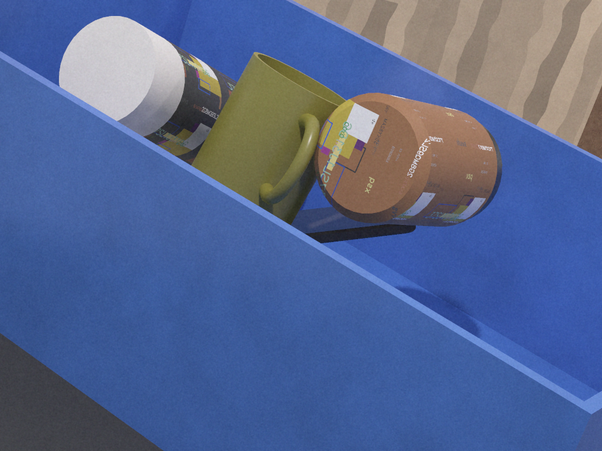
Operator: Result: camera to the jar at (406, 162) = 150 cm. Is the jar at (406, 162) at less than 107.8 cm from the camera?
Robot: nope
